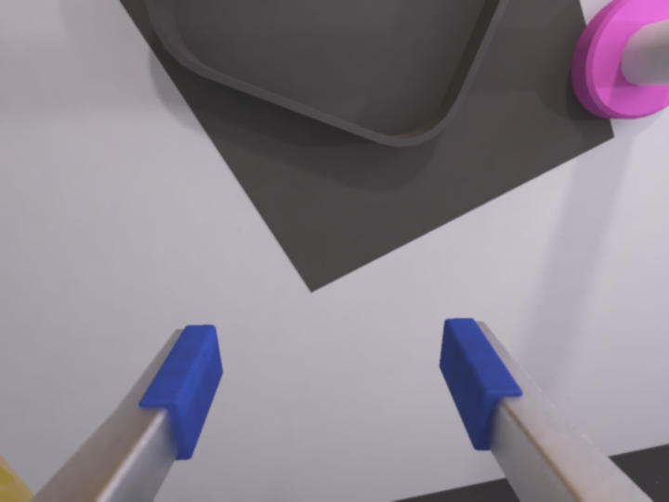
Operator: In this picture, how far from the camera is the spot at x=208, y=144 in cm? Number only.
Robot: 31
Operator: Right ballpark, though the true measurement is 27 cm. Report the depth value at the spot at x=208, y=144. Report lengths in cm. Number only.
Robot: 27
